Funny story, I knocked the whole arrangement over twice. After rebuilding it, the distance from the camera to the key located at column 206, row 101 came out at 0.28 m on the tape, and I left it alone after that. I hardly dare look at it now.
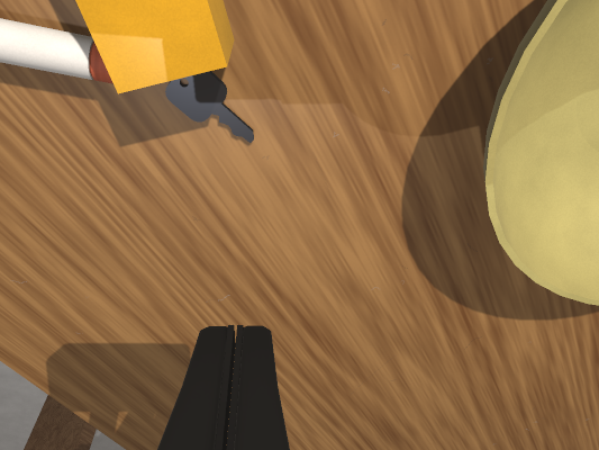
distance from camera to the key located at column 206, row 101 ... 0.28 m.
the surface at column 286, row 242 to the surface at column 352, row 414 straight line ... 0.236 m.
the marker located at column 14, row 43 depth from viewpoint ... 0.239 m.
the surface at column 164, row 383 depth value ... 0.442 m.
